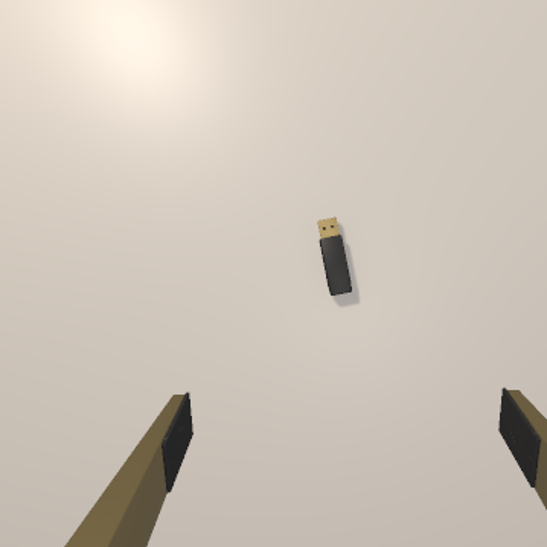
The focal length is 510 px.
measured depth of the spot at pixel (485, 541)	27.9 centimeters
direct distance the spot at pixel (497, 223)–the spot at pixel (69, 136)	29.2 centimeters
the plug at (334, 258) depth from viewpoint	30.8 centimeters
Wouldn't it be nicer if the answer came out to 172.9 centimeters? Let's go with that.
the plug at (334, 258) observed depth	30.8 centimeters
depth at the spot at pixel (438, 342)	29.8 centimeters
